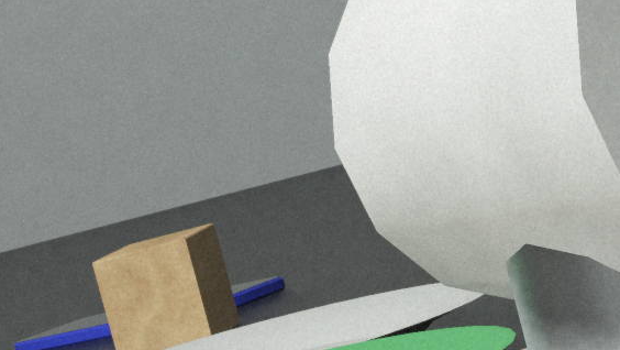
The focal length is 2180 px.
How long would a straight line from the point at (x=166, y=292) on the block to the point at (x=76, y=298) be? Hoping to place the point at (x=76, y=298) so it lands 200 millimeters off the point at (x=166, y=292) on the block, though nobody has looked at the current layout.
Roughly 692 millimeters.
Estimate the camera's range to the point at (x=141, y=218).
About 3343 millimeters from the camera.
